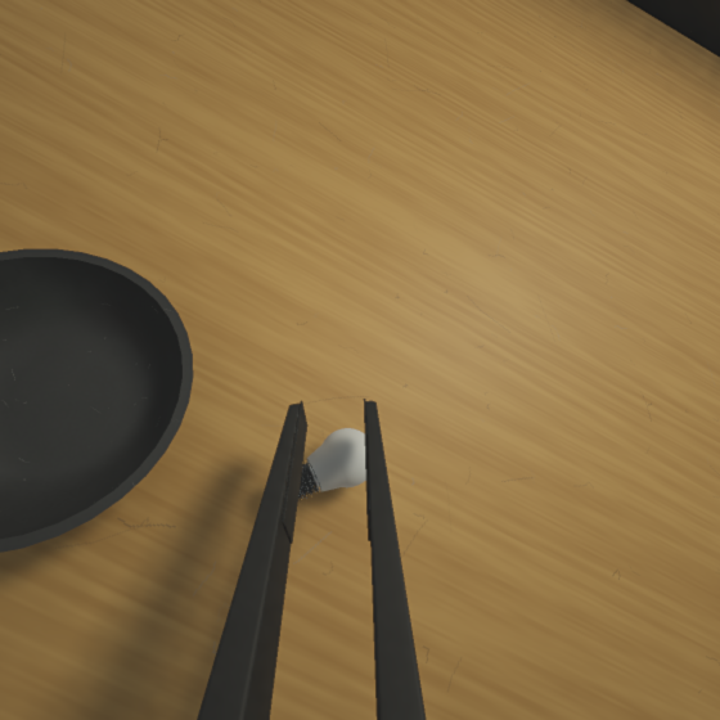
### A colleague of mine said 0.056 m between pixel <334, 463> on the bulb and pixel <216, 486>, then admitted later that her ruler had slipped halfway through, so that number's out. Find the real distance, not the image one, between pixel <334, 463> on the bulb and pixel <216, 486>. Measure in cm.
4.2 centimetres.

